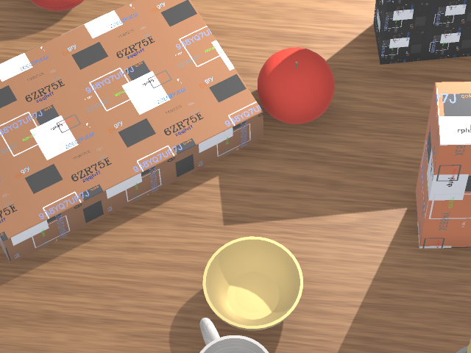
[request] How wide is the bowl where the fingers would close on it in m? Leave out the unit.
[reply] 0.1
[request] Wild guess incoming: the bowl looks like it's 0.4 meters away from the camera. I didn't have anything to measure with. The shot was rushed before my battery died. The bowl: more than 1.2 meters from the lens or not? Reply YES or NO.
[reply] YES
